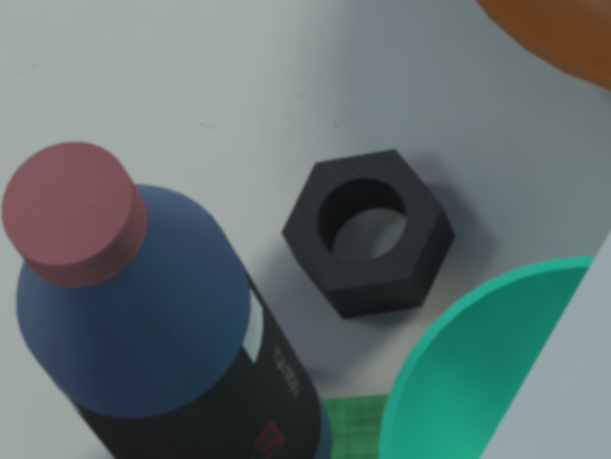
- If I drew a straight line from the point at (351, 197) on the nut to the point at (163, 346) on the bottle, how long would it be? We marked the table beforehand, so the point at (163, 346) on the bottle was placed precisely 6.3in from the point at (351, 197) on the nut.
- 6.3in.
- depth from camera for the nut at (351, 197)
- 36.7in.
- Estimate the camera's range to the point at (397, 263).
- 35.8in.
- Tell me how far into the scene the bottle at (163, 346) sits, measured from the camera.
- 31in.
